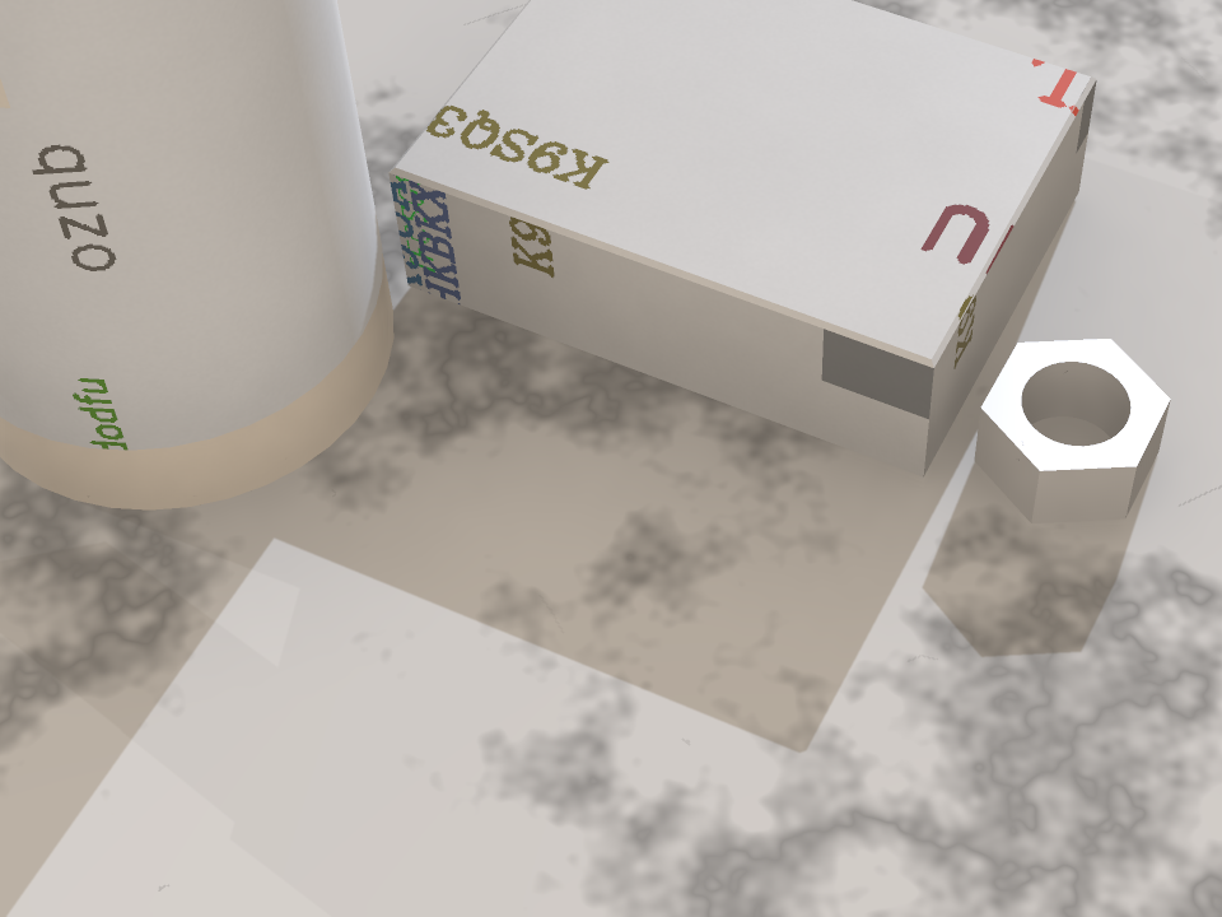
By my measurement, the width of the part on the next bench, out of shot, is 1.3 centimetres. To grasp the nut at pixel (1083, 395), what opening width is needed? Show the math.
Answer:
Depth ≈ 35.3 cm
Opposite edges: (990, 390), (1149, 470)
Size in pixels = √((1149 − 990)² + (470 − 390)²) = 178 px
Focal length ≈ 2300 px
Physical size = depth × size in pixels ÷ focal length = 35.3 × 178 ÷ 2300 = 2.7 cm
